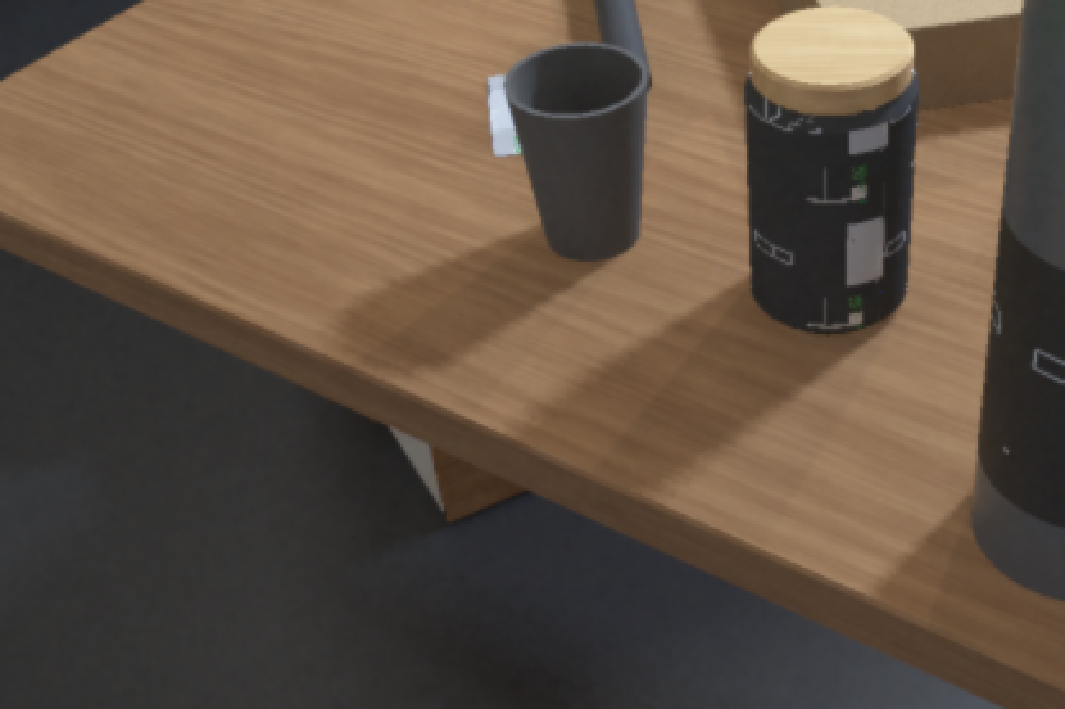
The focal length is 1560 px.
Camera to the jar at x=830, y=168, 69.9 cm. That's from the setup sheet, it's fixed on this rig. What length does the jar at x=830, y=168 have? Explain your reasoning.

Distance from the camera = 69.9 cm (your figure)
Edges: (831, 8), (831, 332)
Apparent size = 332 − 8 = 324 px
True size = distance from the camera × apparent size ÷ focal length = 69.9 × 324 ÷ 1560 = 14.5 cm
